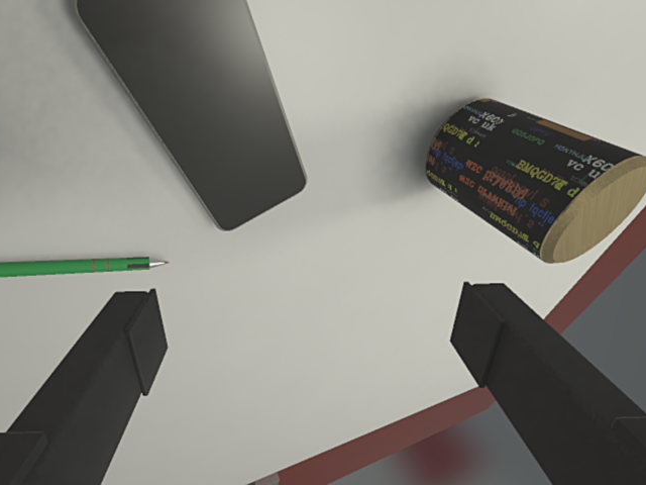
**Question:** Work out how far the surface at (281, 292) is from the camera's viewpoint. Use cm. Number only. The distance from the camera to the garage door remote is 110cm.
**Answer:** 29.8

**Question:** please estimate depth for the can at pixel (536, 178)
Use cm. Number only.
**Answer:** 21.2

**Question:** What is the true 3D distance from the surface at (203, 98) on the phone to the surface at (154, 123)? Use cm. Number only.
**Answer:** 2.7

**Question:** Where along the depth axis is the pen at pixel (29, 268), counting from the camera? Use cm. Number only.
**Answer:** 17.2

